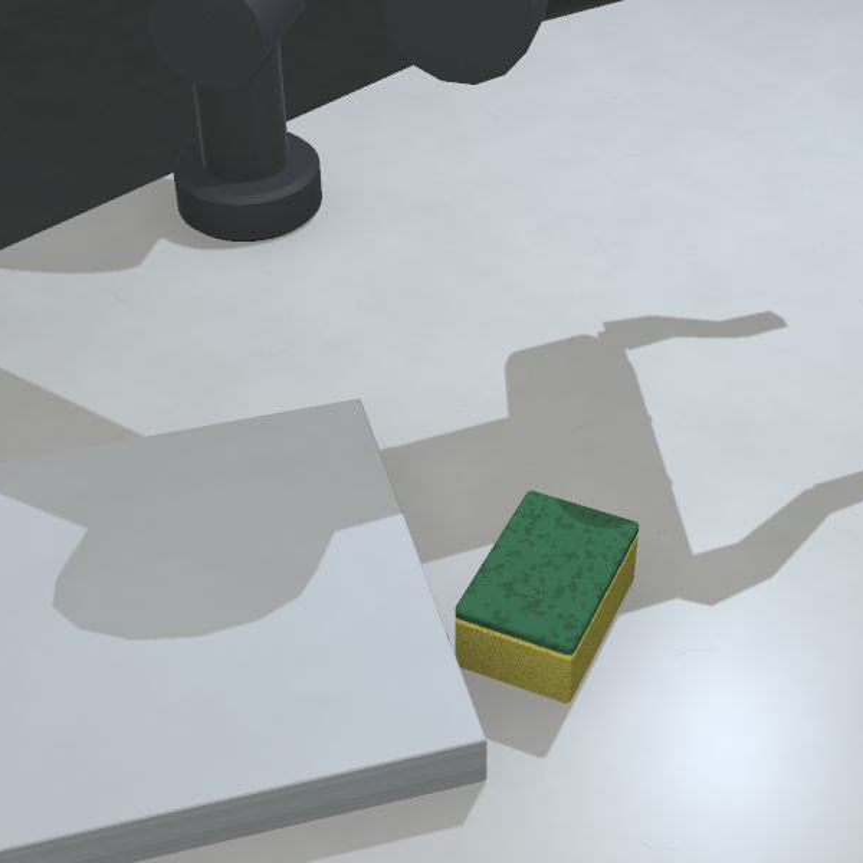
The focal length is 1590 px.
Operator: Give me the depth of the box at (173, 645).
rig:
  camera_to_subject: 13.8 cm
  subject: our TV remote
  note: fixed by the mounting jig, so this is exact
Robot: around 73.1 cm
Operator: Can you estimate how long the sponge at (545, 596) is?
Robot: around 9.7 cm
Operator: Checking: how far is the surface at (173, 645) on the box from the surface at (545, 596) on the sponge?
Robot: around 17.4 cm
